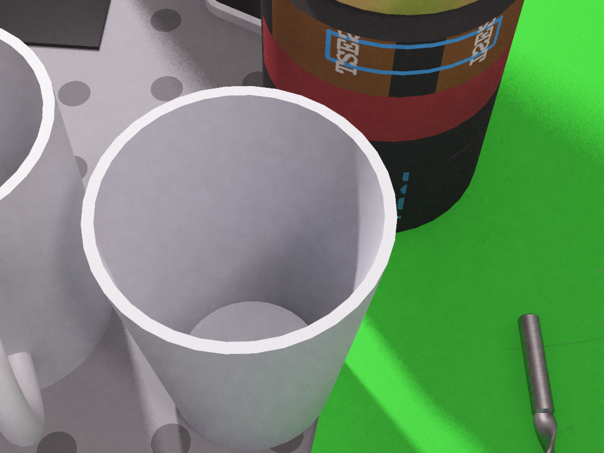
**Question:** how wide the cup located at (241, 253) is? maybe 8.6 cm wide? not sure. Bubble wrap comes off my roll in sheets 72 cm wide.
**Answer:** Approximately 7.5 cm.

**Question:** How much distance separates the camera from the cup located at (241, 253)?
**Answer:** Approximately 31.8 cm.

